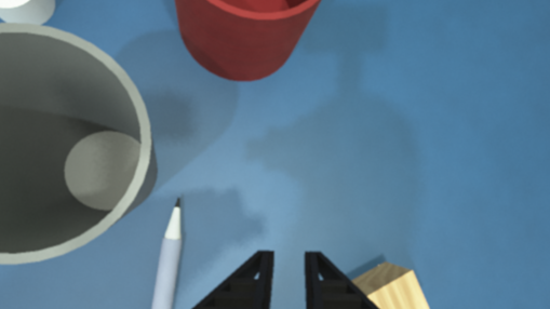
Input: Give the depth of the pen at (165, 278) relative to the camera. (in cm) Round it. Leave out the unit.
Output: 21
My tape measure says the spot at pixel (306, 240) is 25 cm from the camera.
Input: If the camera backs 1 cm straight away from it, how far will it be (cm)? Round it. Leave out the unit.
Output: 26
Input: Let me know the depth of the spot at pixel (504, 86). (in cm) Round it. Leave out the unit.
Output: 30
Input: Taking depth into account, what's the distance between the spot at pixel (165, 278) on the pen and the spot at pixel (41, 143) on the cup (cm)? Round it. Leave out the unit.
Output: 10
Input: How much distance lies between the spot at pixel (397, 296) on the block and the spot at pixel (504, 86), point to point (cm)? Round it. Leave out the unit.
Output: 20
